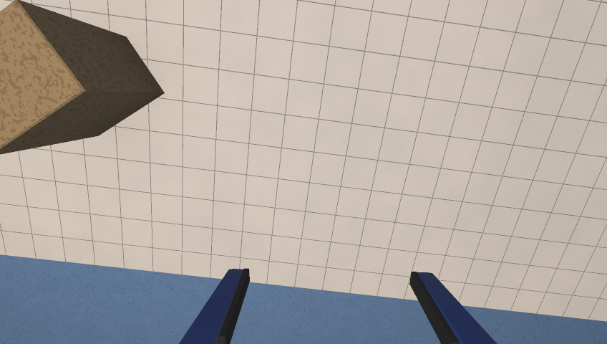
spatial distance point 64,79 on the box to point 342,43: 165 millimeters.
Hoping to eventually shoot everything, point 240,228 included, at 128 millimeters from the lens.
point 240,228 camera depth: 234 millimeters.
